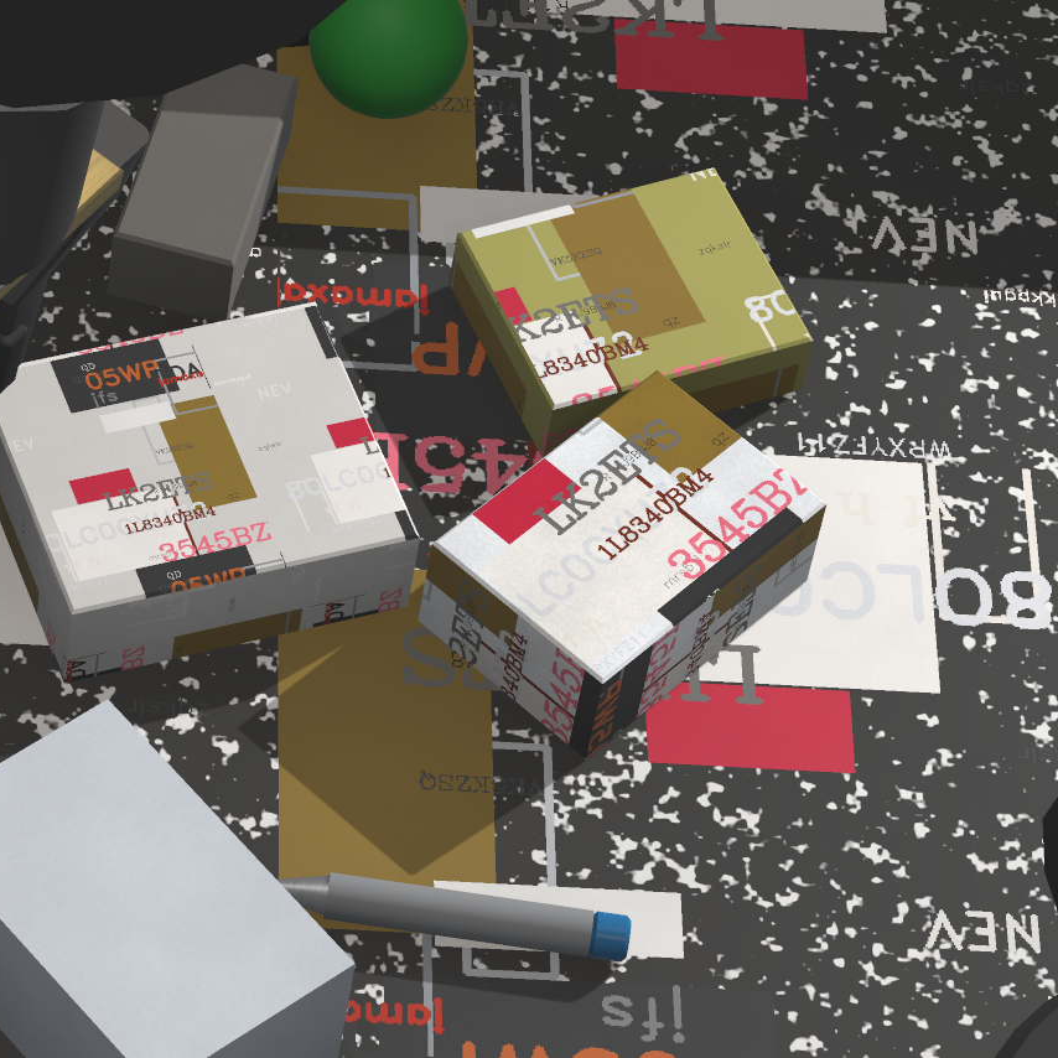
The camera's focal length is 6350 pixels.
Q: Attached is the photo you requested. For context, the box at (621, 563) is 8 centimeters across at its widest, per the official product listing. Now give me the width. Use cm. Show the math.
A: True span ≈ 8.0 cm (your figure)
Answer: 8.0 cm
